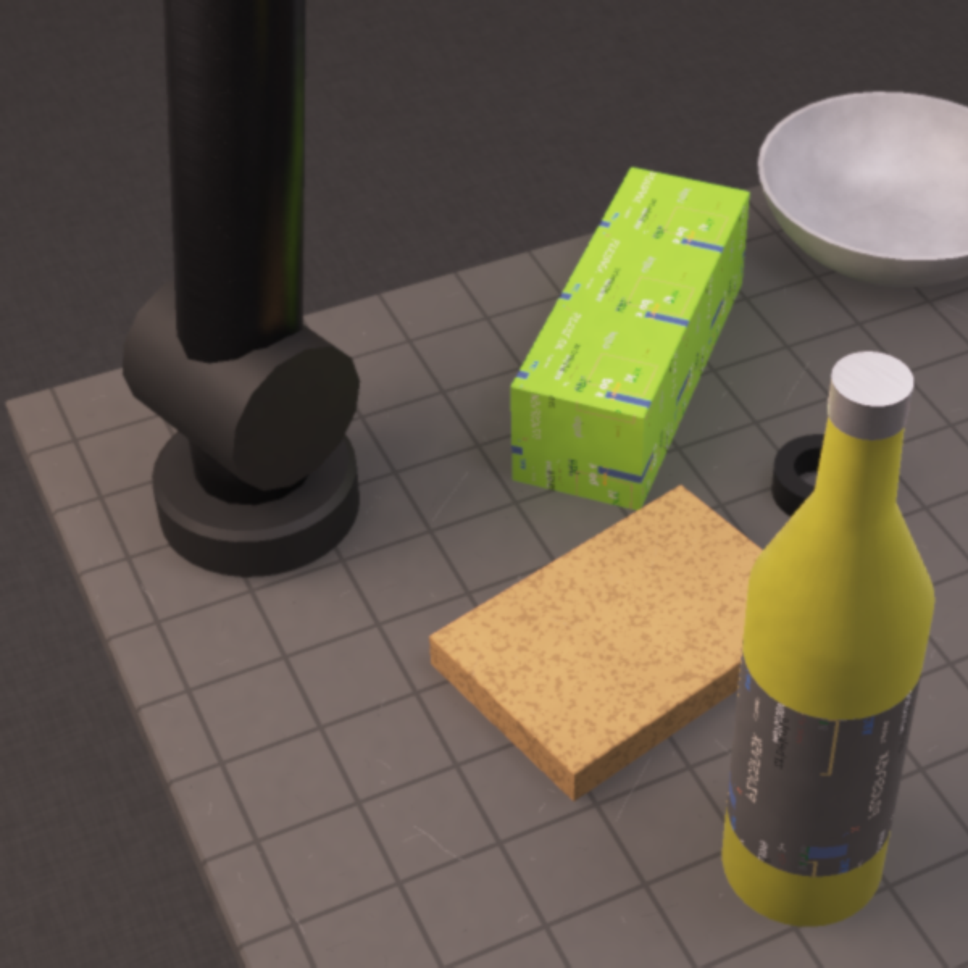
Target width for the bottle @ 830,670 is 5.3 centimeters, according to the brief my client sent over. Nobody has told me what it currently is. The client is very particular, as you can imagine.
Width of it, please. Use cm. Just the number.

7.3

